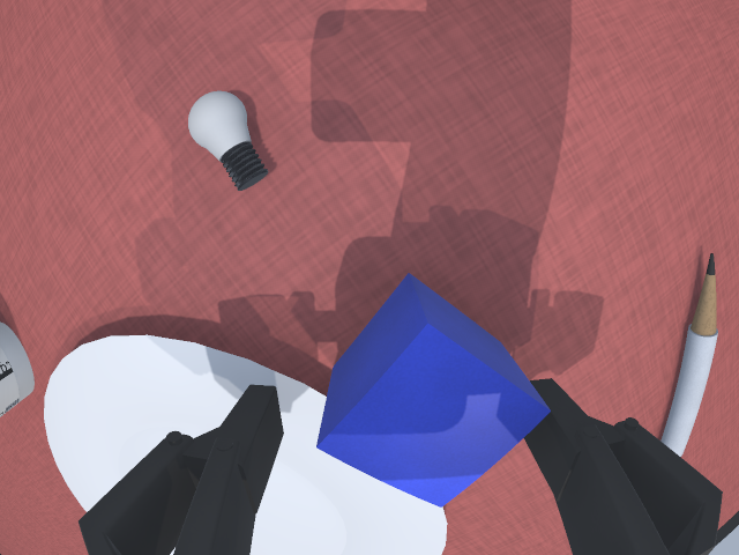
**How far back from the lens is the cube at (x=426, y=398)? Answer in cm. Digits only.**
8.4

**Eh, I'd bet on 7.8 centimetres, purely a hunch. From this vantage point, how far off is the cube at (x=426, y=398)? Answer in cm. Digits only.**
8.4

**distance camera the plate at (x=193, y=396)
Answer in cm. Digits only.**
12.6

